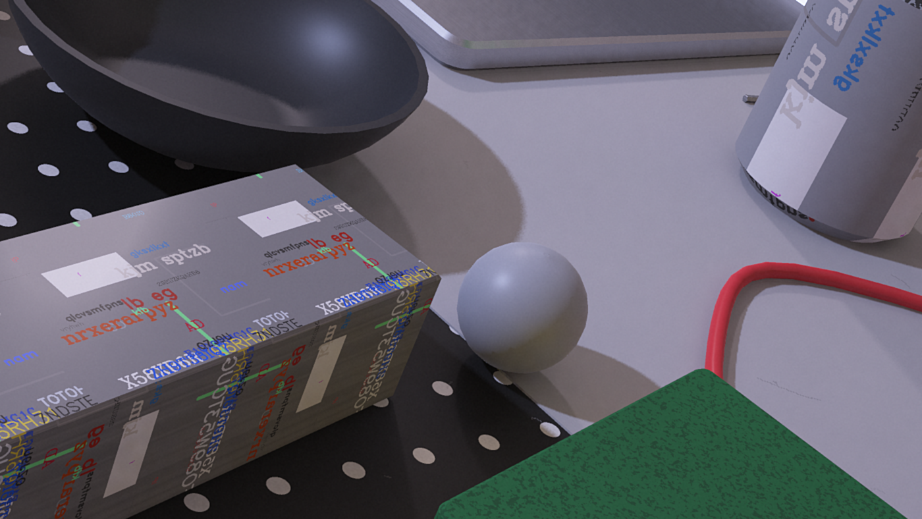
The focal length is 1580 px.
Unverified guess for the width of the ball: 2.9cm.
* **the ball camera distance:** 38.7cm
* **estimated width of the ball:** 3.3cm
